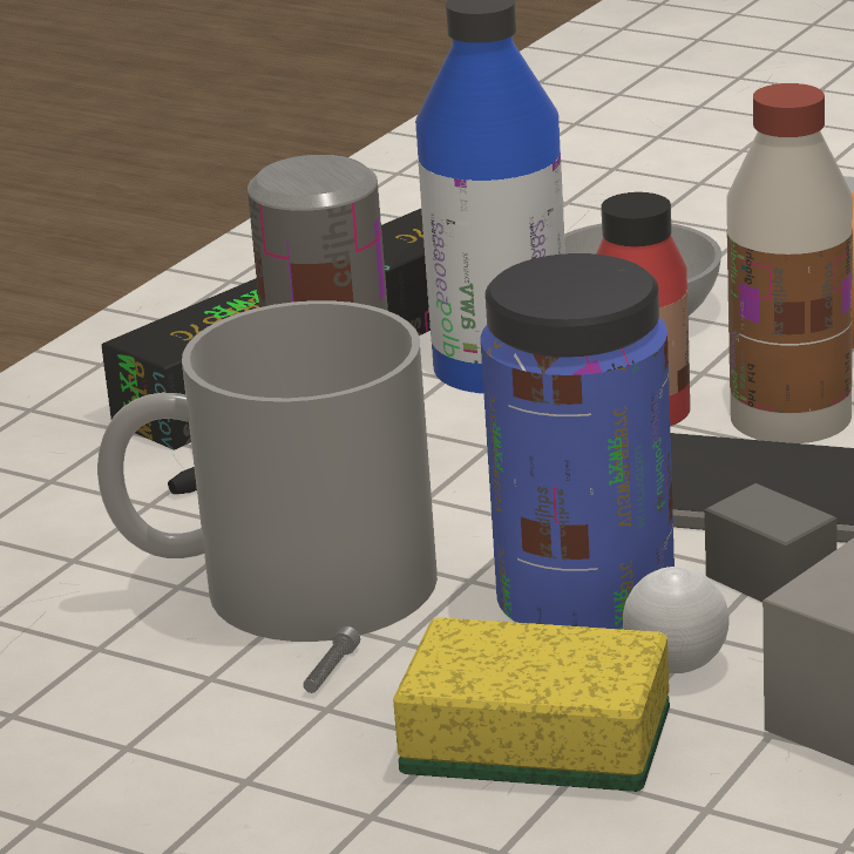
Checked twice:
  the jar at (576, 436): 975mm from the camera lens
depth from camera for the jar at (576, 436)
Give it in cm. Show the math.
Distance ≈ 97.5 cm, as given
No estimate is needed, so the answer is 97.5 cm.
